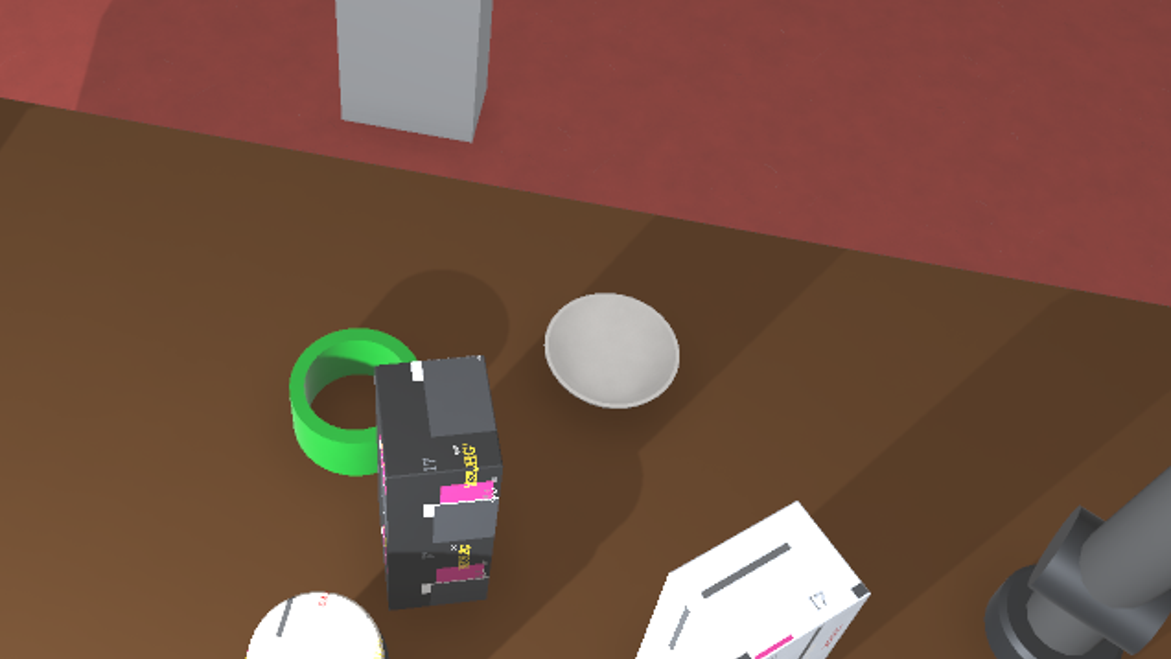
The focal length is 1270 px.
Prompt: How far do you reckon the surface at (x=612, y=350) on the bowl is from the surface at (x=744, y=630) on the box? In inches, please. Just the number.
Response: 13

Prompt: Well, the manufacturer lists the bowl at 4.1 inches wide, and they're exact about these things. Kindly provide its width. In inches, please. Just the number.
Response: 4.1

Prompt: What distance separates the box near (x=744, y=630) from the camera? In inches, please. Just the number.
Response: 27.7

